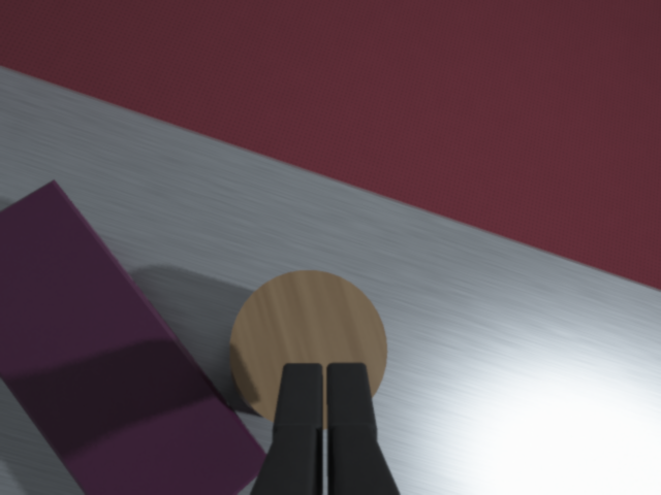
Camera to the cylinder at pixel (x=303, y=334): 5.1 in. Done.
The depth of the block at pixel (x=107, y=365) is 5.1 in.
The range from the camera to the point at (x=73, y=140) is 7.3 in.
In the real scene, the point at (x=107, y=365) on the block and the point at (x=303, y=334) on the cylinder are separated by 1.9 in, point to point.
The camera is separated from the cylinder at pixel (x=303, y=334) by 5.1 in.
